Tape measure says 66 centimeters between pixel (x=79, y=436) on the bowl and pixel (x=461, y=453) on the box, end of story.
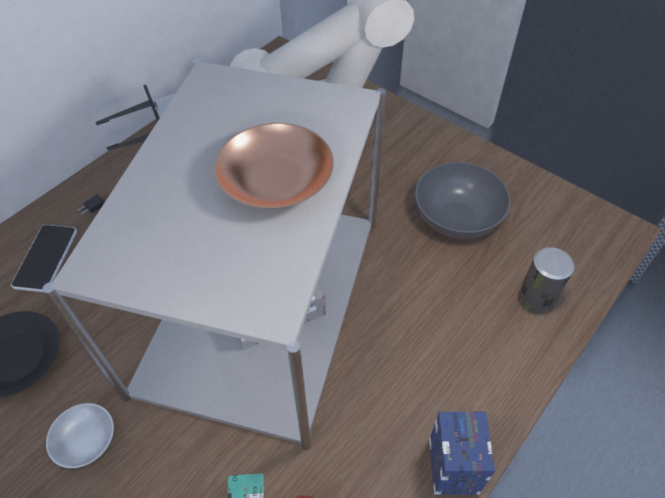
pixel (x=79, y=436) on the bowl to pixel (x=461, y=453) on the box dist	66 centimeters
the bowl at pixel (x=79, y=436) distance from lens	106.6 centimeters
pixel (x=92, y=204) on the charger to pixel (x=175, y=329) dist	39.9 centimeters
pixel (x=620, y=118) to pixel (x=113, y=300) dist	250 centimeters
